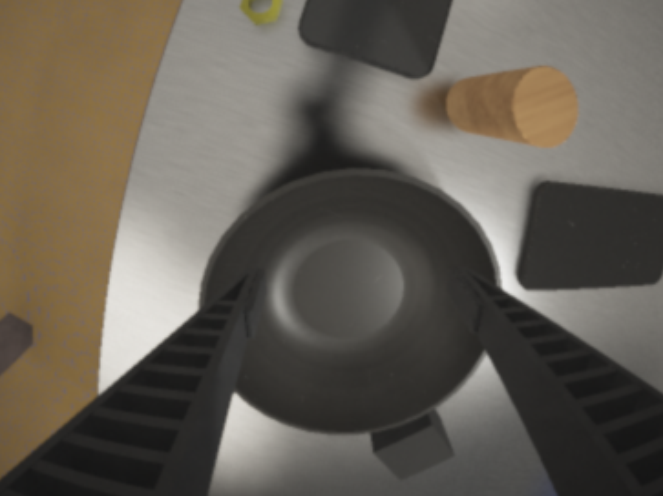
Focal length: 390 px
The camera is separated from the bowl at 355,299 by 232 millimetres.
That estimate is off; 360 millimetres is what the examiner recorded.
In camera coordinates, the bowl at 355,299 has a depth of 360 millimetres.
